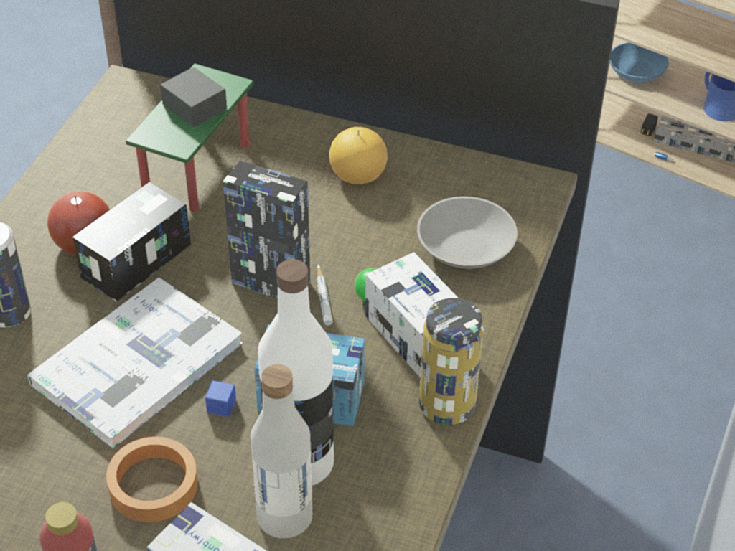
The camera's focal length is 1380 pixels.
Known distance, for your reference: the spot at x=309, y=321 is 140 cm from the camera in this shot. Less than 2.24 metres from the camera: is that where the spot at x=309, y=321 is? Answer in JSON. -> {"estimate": true}
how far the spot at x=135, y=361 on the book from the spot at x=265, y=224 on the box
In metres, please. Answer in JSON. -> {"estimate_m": 0.23}
